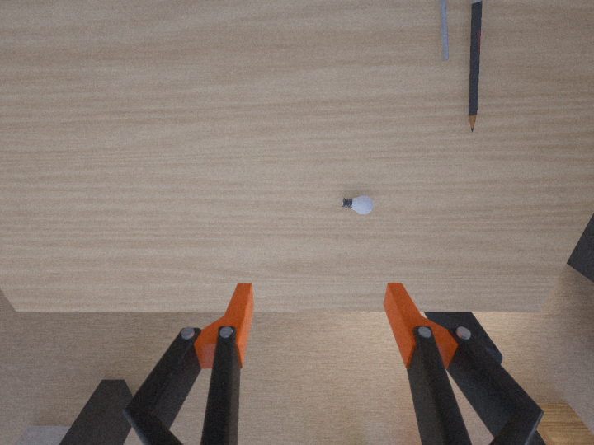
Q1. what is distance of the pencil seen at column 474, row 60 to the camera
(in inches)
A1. About 11.5 inches from the camera.

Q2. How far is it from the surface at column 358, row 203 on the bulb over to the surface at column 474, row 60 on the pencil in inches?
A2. Somewhere around 7.8 inches.

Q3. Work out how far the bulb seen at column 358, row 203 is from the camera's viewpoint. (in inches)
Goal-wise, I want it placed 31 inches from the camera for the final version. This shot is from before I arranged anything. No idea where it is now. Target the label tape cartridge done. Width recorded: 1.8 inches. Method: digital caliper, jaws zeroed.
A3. That's 14.2 inches.

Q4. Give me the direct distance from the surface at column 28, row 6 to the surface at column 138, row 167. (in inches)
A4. Close to 7.3 inches.

